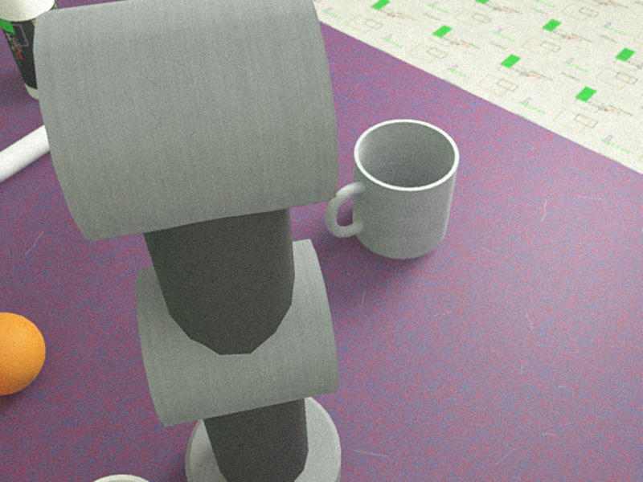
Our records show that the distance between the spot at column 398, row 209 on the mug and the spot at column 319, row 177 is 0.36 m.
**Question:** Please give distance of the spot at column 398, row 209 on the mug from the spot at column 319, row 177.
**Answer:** 0.36 m

